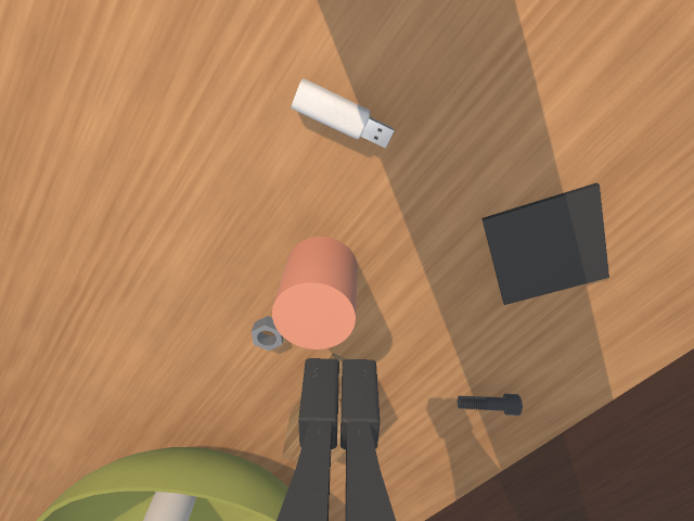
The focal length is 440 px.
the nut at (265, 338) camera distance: 25cm
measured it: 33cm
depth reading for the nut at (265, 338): 33cm
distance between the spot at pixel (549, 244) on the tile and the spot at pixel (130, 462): 34cm
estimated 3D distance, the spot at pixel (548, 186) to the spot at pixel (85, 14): 27cm
